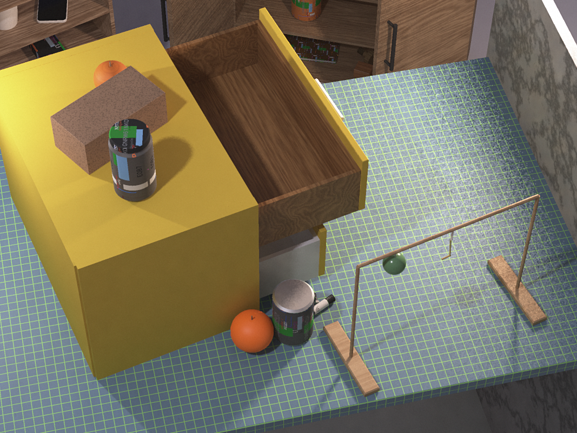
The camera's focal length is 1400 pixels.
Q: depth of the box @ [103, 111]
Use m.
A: 2.34 m
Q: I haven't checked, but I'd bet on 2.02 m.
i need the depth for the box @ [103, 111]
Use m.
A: 2.34 m
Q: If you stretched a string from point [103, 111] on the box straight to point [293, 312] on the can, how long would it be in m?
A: 0.48 m
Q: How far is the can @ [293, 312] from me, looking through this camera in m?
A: 2.44 m
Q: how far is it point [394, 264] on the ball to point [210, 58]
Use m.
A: 0.61 m
